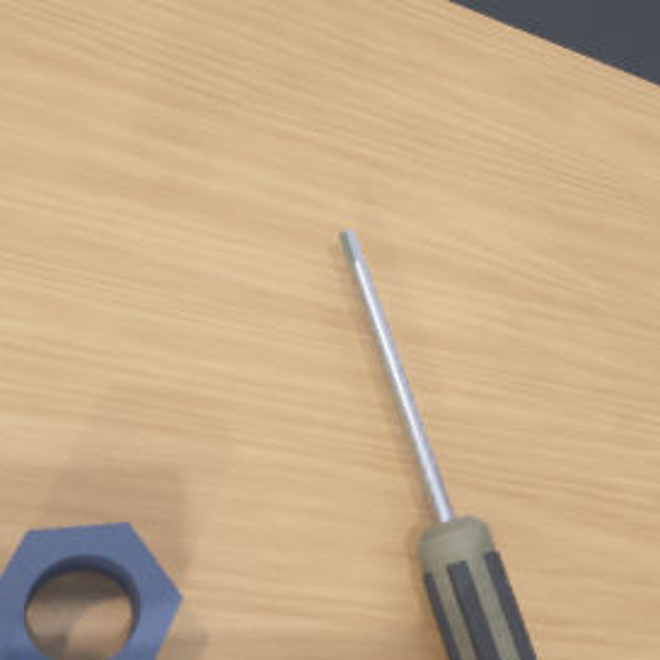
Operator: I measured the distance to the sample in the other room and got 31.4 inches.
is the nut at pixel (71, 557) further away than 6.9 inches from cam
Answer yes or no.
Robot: no
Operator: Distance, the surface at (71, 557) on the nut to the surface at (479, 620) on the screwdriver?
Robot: 3.5 inches
